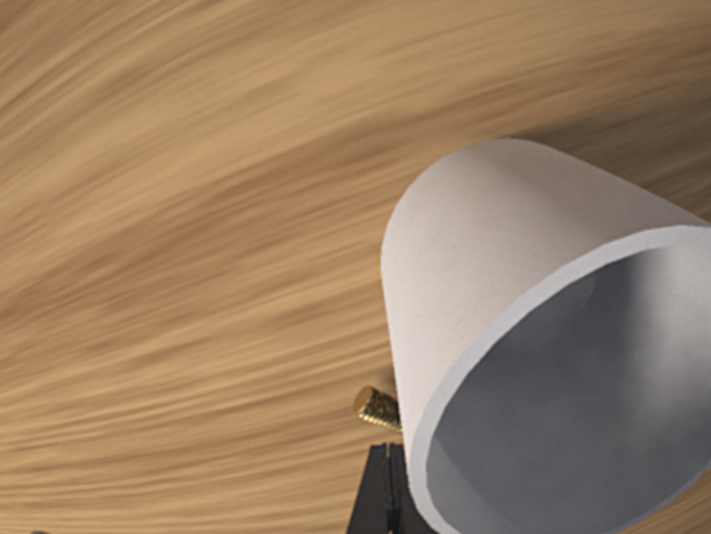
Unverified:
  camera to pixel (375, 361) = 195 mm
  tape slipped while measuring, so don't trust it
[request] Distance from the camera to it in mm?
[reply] 164
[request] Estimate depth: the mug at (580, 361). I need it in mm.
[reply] 138
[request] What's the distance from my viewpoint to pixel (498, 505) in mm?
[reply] 97
